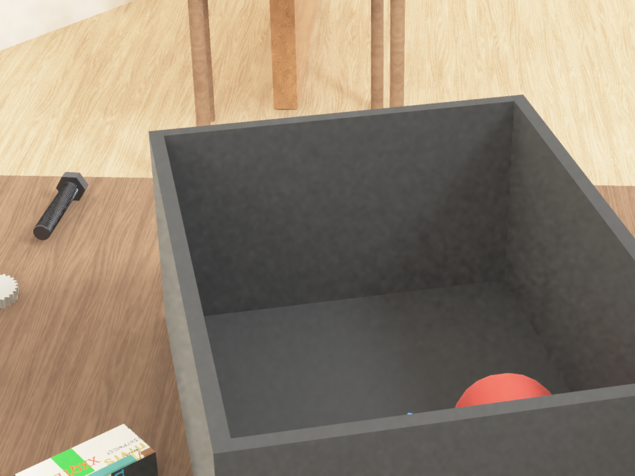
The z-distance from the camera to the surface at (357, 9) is 3748 millimeters.
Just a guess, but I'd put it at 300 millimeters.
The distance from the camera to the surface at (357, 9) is 3748 millimeters.
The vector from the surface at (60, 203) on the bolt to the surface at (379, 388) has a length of 396 millimeters.
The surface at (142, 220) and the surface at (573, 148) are 1848 millimeters apart.
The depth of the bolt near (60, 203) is 1302 millimeters.
